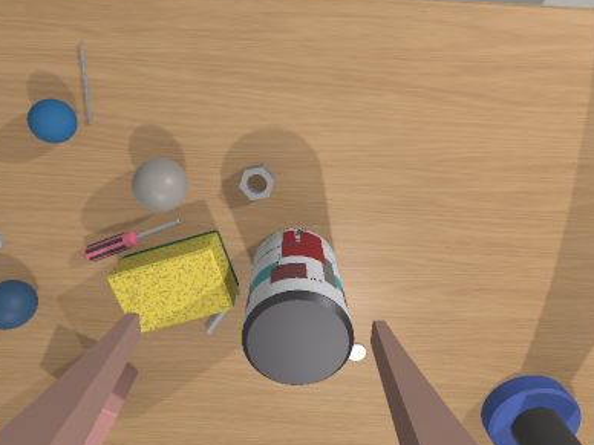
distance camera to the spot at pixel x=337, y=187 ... 342mm
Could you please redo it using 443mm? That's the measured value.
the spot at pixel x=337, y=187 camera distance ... 443mm
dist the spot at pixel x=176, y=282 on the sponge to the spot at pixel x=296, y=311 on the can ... 155mm
